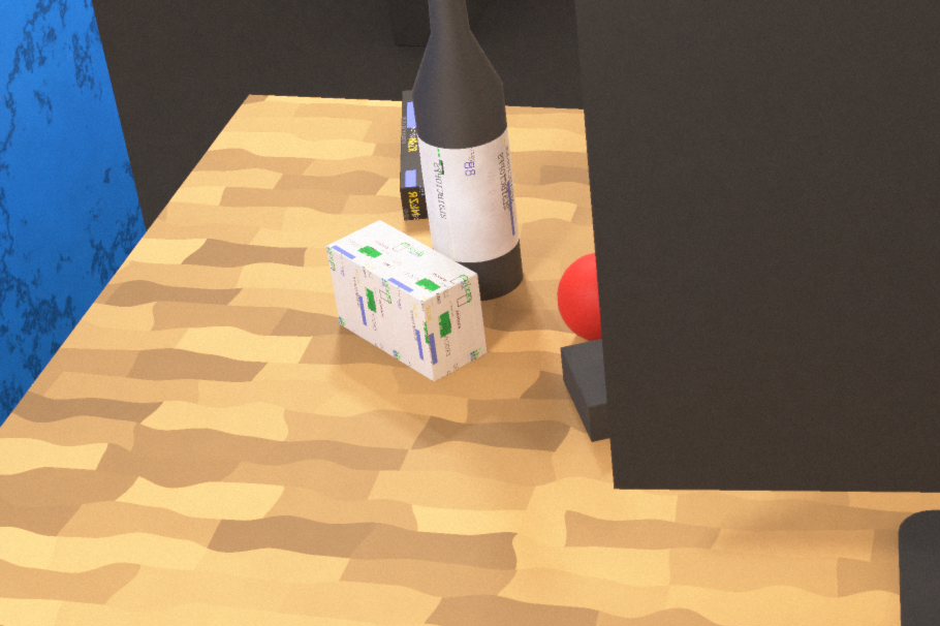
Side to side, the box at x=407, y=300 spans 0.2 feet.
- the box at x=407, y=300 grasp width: 0.2 feet.
